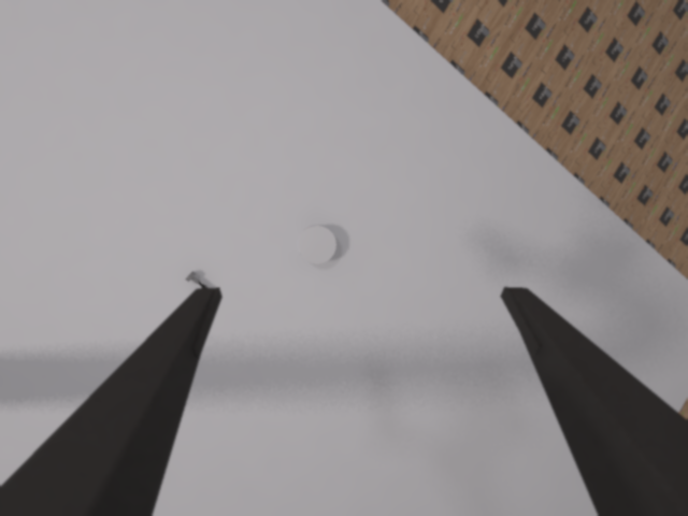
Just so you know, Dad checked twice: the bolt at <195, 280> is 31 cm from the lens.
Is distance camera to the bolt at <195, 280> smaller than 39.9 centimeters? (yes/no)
yes

